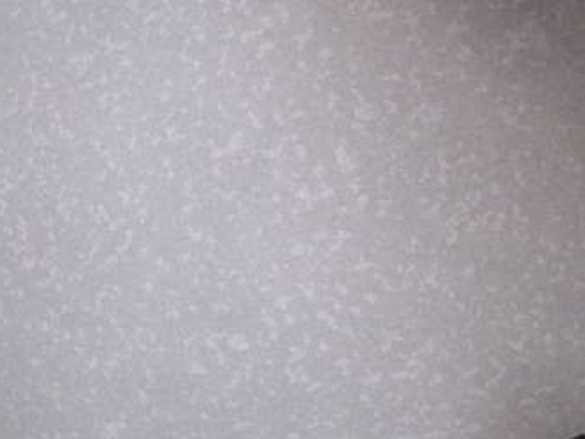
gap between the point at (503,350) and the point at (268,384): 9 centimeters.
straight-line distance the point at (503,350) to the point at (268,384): 9 centimeters
